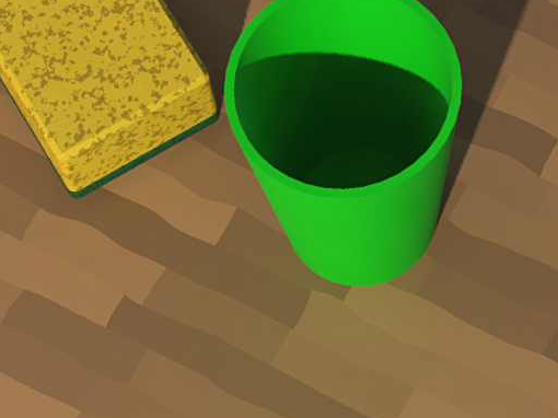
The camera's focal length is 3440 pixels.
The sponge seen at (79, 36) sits 117.1 cm from the camera.
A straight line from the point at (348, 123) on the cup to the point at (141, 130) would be 7 cm long.
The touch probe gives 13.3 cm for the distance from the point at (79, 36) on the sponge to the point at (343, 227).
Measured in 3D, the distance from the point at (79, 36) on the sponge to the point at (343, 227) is 13.3 cm.
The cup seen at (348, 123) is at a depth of 118.2 cm.
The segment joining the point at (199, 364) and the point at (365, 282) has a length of 6.4 cm.
